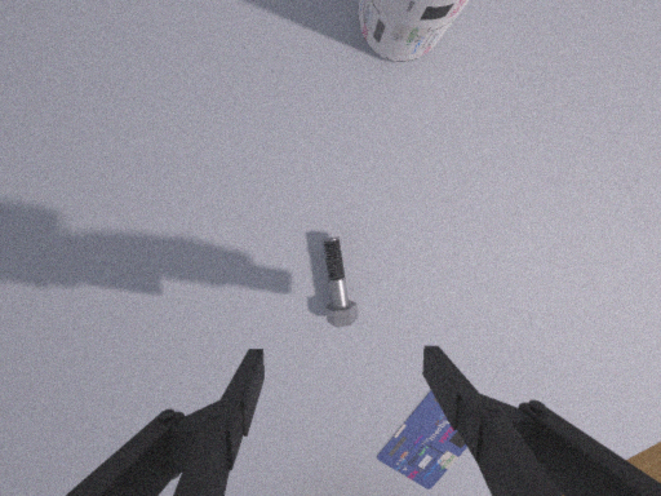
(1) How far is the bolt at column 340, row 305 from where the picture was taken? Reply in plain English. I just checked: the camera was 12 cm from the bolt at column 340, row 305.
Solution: The camera sees the bolt at column 340, row 305 at a depth of 12 cm.
